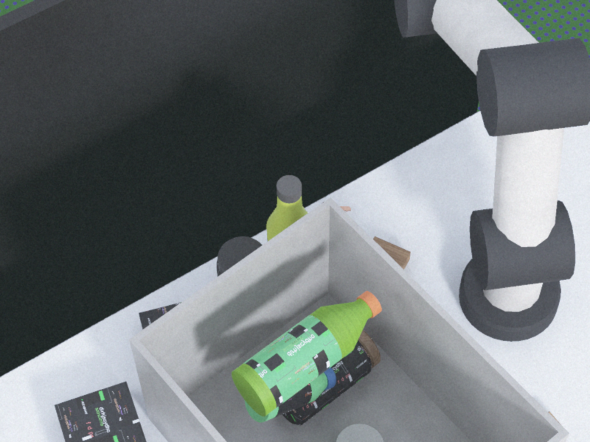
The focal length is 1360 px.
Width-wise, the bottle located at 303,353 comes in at 0.06 m.
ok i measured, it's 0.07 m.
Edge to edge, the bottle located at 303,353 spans 0.07 m.
